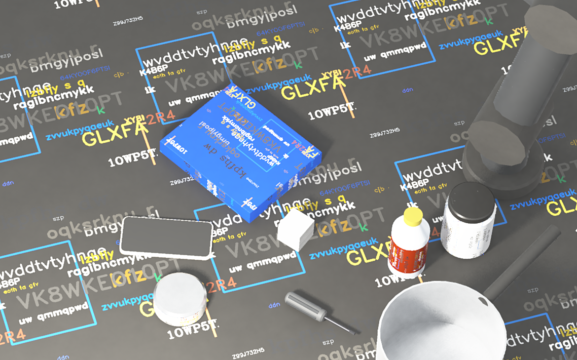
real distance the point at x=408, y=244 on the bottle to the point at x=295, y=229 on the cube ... 0.2m
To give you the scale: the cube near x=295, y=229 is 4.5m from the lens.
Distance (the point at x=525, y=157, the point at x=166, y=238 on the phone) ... 0.65m
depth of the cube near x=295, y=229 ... 4.5m
